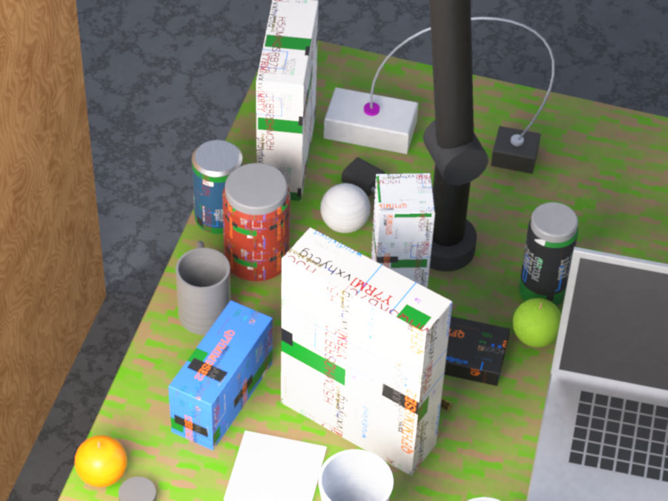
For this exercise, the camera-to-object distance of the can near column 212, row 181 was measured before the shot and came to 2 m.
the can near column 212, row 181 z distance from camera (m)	2
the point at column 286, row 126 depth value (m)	2.02
